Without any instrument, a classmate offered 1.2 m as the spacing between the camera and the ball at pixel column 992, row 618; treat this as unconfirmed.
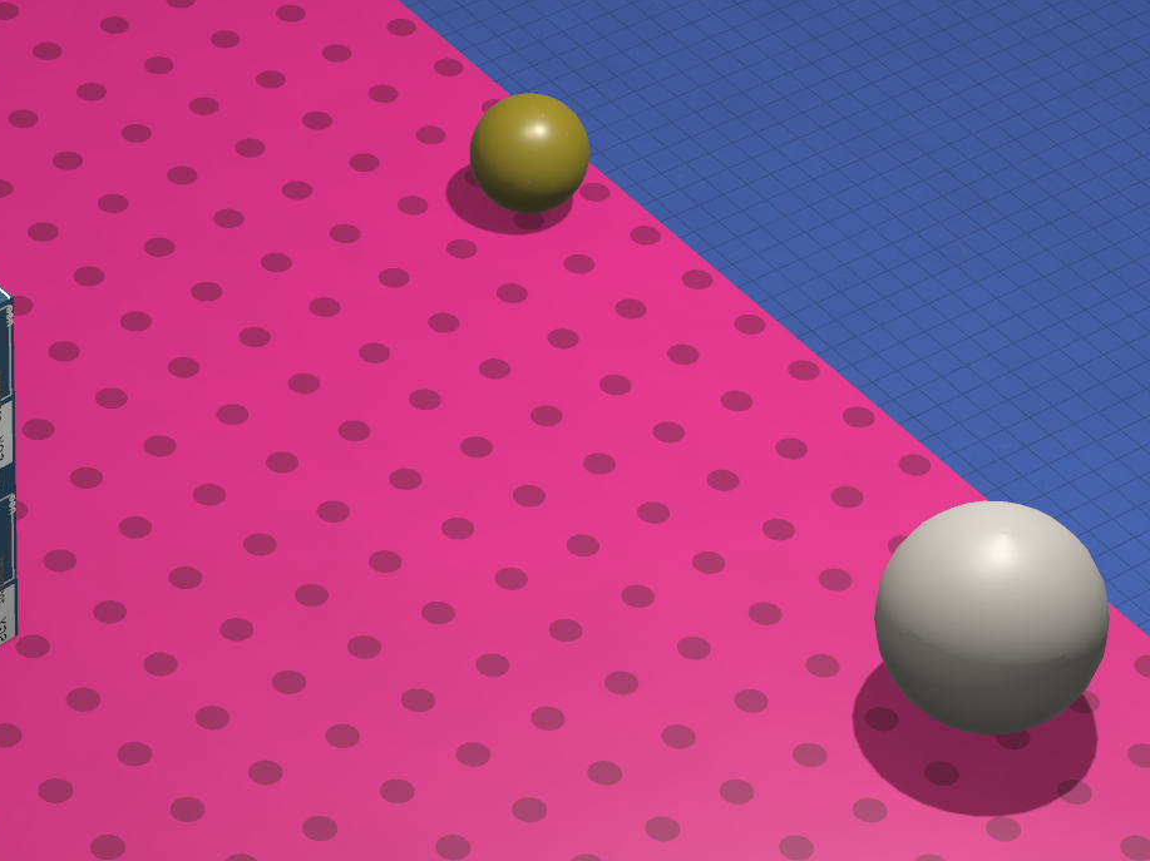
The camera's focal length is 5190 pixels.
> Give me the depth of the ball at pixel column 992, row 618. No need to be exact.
1.6 m
